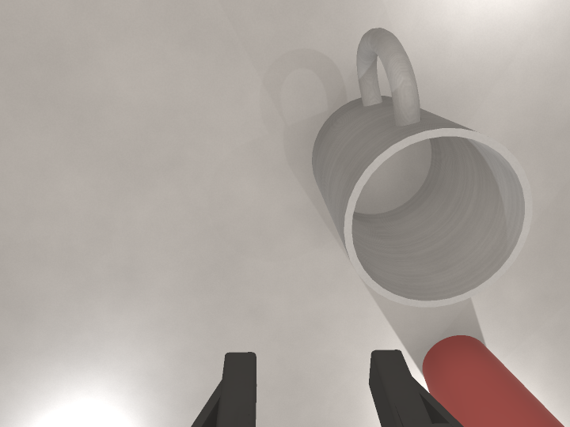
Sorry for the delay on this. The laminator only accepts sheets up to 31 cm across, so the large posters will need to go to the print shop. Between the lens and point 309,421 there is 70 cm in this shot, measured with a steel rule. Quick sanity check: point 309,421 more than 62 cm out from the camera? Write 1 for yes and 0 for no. 1
